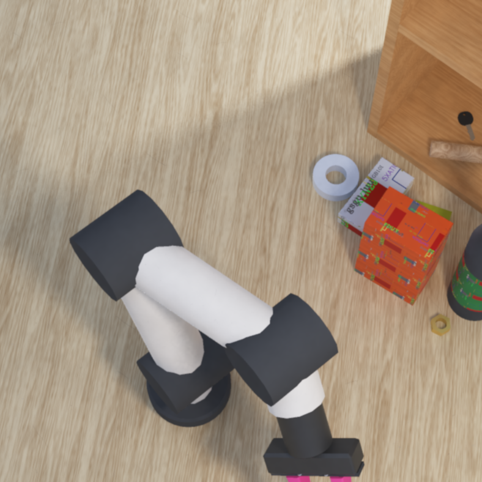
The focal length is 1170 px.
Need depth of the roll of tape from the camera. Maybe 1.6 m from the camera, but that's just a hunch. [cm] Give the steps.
True size: about 6.8 cm
Edges: (312, 177), (358, 177)
Apparent size = 358 - 312 = 46 px
Depth = focal length * true size / apparent size = 1170 * 6.8 / 46 = 173.0 cm
